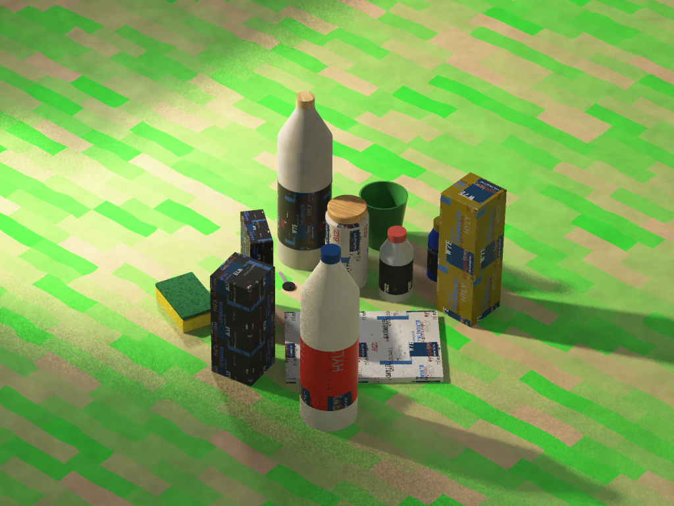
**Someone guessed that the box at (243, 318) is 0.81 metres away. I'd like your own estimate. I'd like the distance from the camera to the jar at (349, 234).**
4.53 metres

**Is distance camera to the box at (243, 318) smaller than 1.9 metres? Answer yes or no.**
no

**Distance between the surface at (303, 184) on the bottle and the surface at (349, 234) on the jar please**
0.11 metres

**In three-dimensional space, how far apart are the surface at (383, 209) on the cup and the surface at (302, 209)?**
0.14 metres

